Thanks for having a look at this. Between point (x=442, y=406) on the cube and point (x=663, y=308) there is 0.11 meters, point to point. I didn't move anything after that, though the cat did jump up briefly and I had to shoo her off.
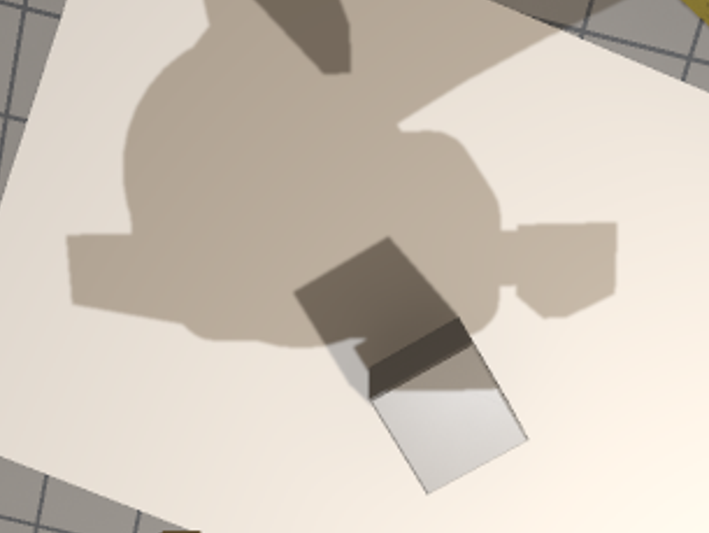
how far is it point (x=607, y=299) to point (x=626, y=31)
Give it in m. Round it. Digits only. 0.11
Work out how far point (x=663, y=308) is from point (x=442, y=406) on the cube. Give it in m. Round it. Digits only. 0.11
